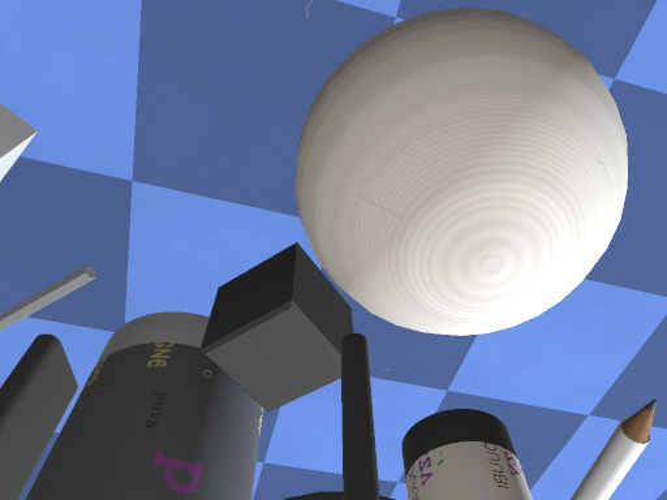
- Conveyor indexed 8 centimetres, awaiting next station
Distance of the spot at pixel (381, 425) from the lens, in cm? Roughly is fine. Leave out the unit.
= 20
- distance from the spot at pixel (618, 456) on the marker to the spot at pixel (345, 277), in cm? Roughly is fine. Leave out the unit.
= 17
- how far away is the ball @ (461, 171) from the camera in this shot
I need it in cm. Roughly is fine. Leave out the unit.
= 8
